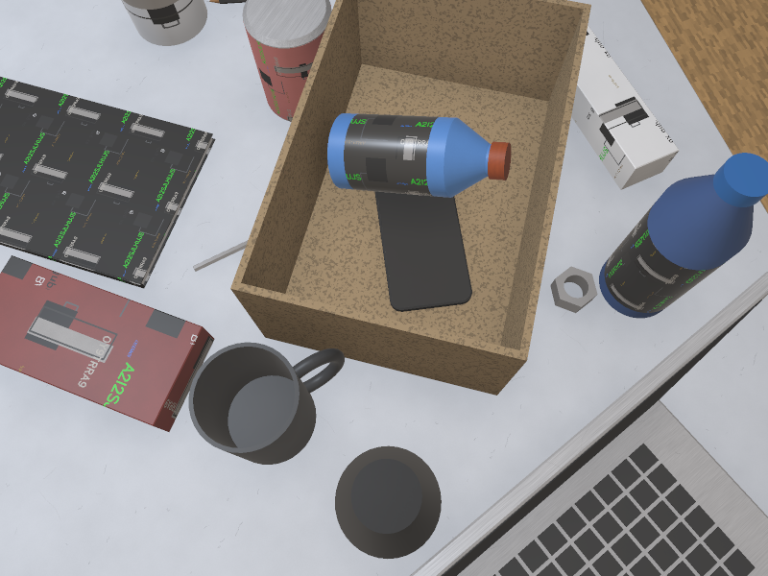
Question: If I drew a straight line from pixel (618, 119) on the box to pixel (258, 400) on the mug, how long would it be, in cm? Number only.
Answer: 39.8

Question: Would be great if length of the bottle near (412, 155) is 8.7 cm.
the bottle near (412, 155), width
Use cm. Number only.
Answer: 6.2

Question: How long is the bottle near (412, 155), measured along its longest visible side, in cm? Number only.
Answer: 15

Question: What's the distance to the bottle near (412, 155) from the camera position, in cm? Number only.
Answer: 48.9

